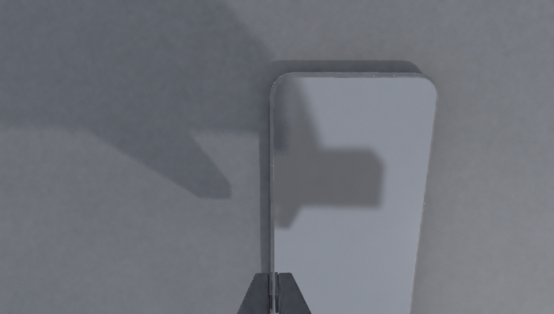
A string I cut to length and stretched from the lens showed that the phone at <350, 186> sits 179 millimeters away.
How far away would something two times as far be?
358 millimeters
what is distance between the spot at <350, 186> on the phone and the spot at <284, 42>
approx. 80 millimeters
